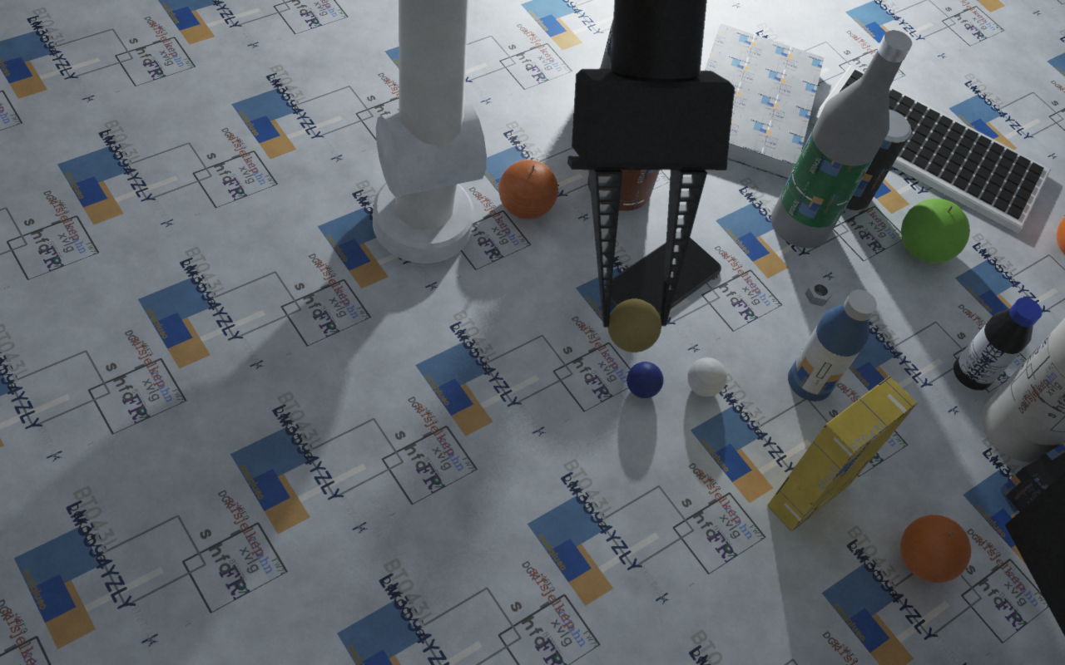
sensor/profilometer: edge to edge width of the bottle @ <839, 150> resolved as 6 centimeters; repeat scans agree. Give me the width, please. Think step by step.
Actual size ≈ 6.0 cm (as stated)
No estimate is needed, so the answer is 6.0 cm.
